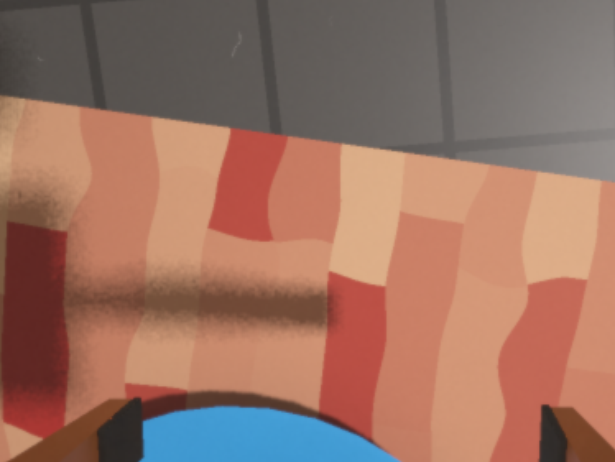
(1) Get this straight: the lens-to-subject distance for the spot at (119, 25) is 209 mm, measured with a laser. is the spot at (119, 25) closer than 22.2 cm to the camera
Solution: Yes
